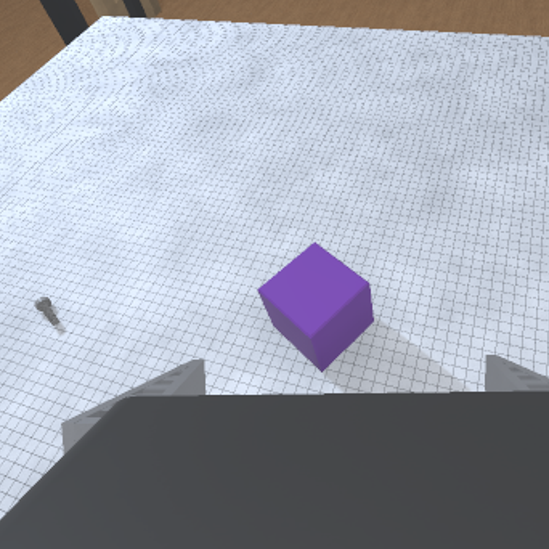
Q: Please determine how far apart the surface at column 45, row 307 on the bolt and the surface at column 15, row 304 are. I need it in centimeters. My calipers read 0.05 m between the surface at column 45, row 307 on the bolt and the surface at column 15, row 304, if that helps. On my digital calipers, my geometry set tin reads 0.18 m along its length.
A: 5 cm
